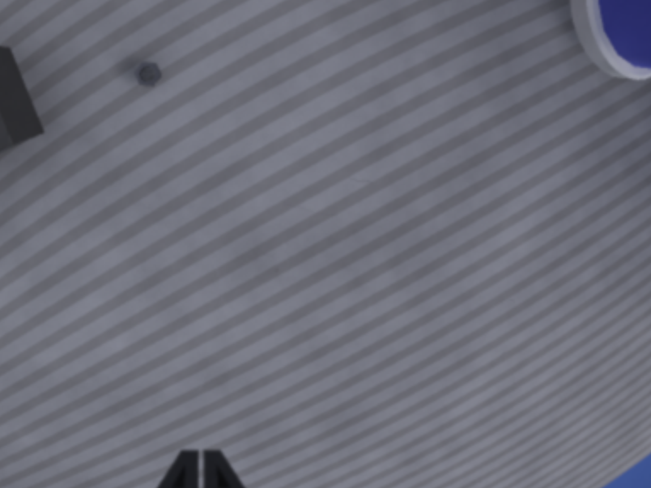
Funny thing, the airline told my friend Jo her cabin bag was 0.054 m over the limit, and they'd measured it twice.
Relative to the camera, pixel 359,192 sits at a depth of 0.31 m.
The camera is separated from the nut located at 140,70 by 0.254 m.
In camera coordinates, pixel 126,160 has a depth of 0.273 m.
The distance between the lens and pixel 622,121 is 0.338 m.
